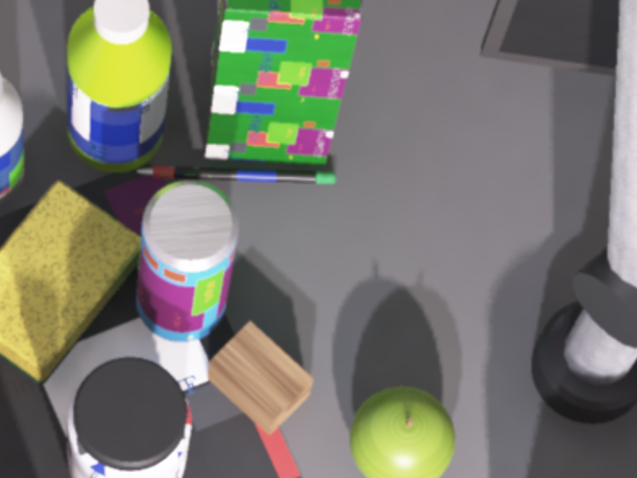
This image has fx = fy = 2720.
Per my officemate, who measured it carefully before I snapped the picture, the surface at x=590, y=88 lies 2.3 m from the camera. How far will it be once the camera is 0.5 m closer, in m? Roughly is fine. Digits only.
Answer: 1.8
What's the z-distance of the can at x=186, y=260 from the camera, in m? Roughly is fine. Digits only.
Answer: 2
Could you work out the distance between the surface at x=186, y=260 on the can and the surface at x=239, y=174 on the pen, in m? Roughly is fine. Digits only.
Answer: 0.2
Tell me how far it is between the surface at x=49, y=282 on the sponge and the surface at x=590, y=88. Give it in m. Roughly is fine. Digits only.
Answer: 0.5
